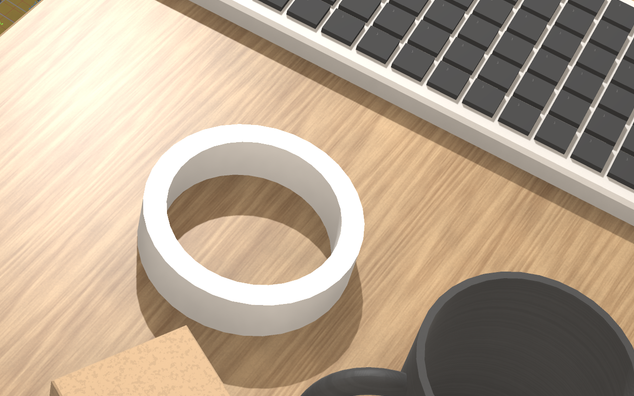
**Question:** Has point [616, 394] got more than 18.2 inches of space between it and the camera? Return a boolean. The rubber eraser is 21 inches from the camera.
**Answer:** true

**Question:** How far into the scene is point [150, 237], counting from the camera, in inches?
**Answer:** Around 26.5 inches.

